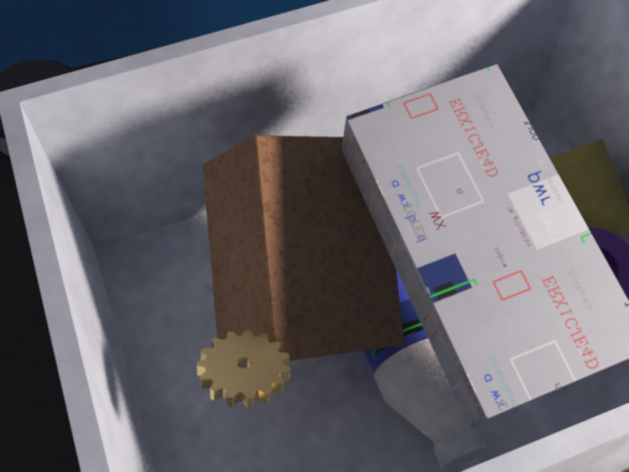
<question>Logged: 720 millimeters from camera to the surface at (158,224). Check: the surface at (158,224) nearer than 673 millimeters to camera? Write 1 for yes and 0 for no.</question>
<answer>0</answer>
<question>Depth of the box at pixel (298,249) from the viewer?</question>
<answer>524 millimeters</answer>
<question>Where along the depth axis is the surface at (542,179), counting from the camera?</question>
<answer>493 millimeters</answer>
